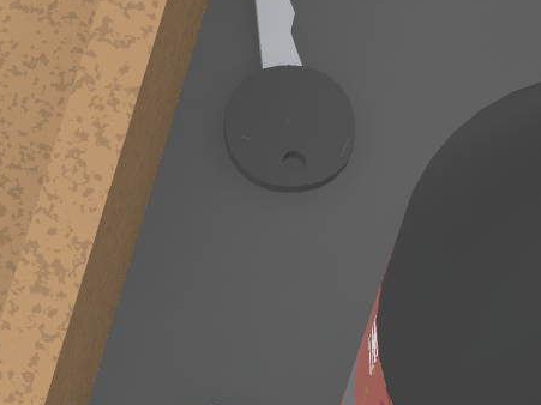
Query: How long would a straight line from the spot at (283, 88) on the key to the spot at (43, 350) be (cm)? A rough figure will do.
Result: 15
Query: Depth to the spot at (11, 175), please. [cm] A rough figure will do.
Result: 67
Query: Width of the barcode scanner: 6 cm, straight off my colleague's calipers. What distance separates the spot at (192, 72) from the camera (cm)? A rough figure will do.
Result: 69
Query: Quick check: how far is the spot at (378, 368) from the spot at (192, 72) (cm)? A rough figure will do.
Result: 15
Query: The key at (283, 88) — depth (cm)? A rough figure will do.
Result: 68
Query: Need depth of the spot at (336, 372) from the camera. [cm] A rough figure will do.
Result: 67
